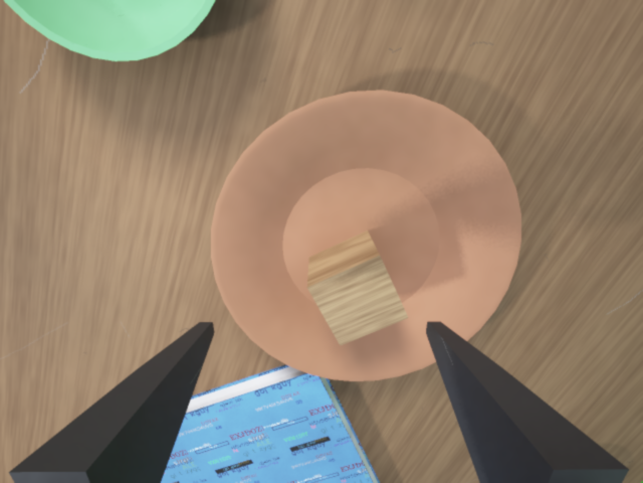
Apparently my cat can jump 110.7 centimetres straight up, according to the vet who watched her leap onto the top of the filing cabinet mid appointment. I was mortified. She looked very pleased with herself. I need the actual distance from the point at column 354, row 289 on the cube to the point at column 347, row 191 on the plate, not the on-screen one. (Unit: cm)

5.5

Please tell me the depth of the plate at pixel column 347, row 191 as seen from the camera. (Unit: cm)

16.7

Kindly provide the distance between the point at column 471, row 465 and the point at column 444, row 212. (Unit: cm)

21.9

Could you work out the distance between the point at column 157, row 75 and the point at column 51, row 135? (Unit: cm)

6.6

